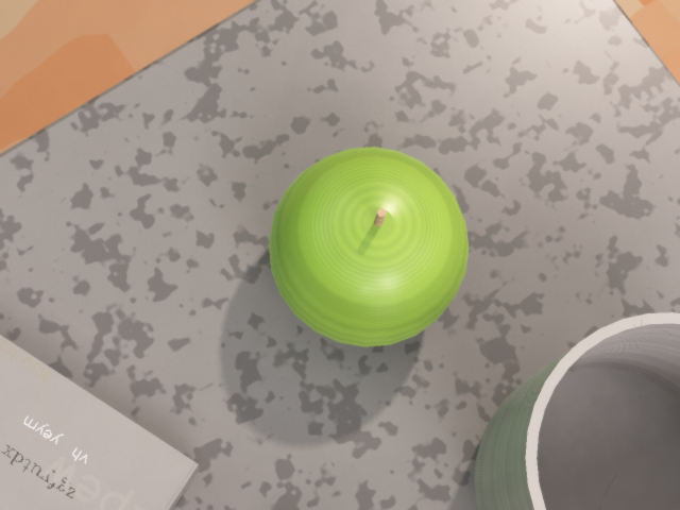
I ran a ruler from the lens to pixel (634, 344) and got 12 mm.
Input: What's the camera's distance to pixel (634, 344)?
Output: Roughly 395 mm. The 12 mm figure must have the wrong number or unit.
